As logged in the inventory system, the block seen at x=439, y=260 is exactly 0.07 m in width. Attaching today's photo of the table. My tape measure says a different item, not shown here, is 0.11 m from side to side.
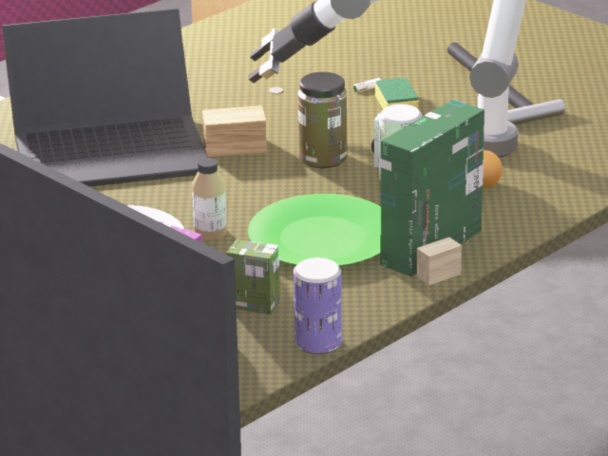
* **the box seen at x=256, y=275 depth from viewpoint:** 3.24 m
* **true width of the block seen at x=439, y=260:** 0.07 m
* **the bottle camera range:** 3.43 m
